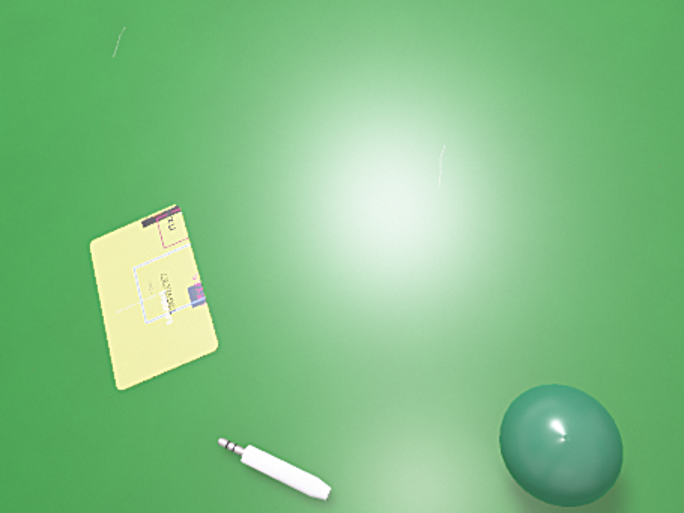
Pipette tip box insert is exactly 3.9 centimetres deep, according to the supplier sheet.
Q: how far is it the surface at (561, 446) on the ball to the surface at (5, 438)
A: 25.6 centimetres.
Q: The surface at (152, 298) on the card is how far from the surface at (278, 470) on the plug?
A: 10.9 centimetres.
